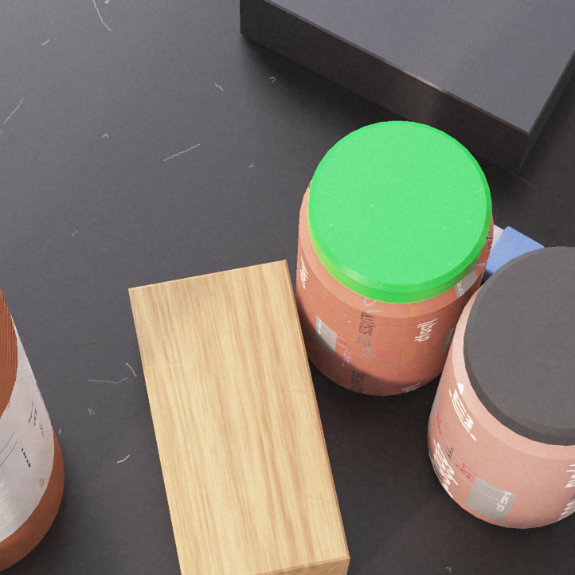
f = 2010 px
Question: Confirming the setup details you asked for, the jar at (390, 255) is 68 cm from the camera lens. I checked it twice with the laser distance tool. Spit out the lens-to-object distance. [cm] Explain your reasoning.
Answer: Distance = 68.0 cm (given)
Answer: 68.0 cm
